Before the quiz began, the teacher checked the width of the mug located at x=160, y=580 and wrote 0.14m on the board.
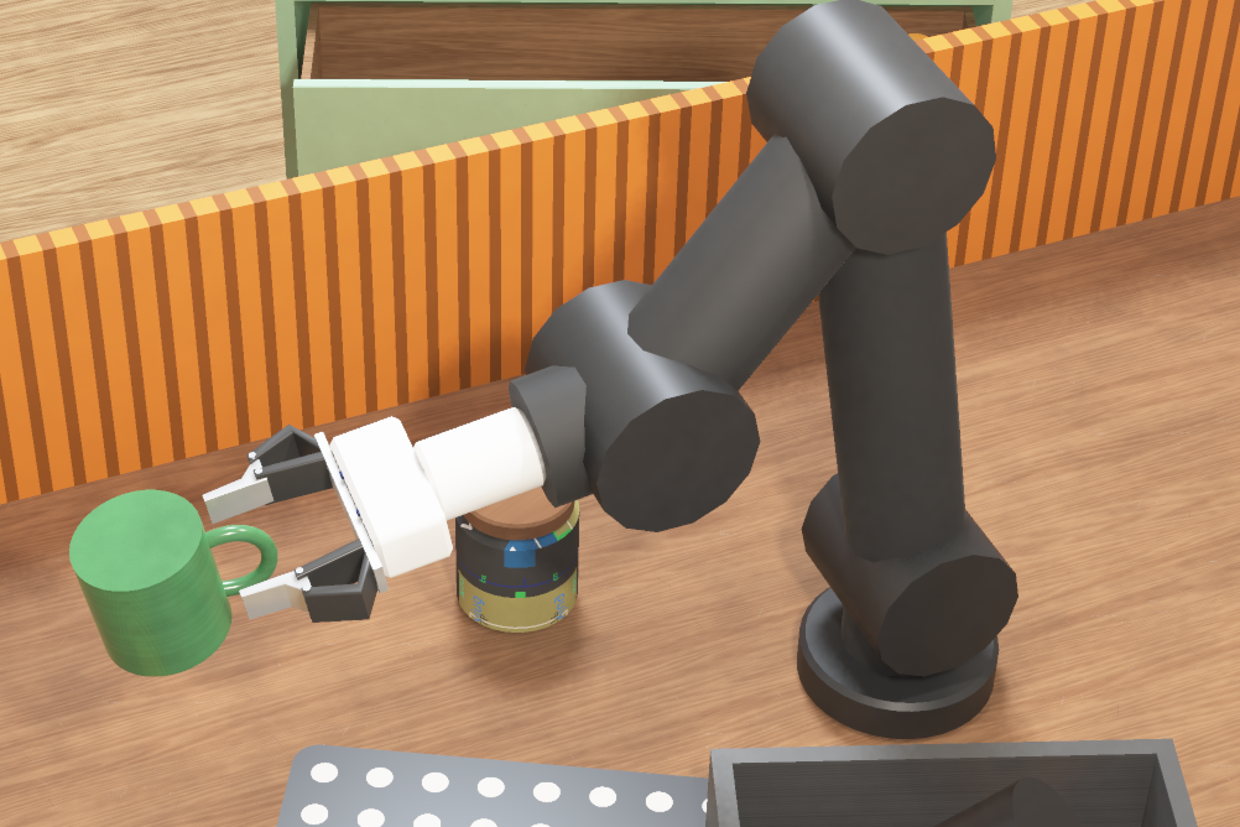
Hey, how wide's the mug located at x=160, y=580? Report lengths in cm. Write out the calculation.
True size ≈ 14.0 cm (from the question)
There's nothing to calculate: the width is 14.0 cm.
